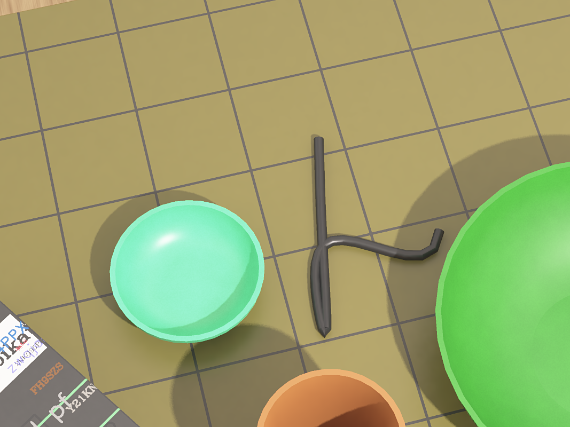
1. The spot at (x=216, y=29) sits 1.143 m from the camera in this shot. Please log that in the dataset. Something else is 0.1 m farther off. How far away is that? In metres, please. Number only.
1.243
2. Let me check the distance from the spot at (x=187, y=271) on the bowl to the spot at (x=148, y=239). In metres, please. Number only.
0.036
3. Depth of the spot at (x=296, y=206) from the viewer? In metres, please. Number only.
1.072
